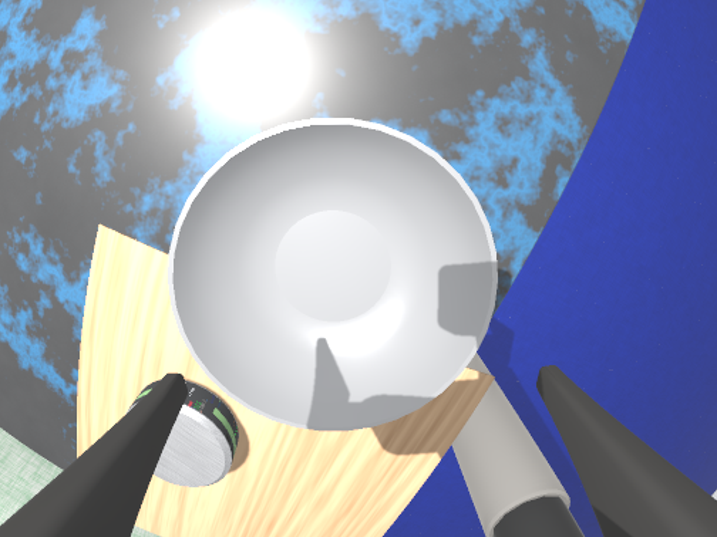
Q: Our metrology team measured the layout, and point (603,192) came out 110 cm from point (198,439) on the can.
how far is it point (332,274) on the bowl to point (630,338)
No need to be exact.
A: about 126 cm
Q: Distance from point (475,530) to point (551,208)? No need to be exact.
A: about 155 cm
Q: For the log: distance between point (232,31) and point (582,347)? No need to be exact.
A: about 122 cm
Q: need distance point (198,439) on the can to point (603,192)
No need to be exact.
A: 110 cm
